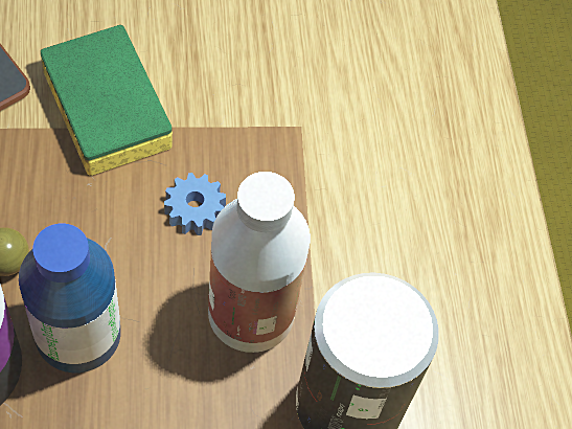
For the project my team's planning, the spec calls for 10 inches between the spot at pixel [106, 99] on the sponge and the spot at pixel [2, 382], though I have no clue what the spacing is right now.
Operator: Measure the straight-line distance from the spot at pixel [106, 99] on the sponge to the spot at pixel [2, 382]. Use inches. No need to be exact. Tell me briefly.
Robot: ~8 inches
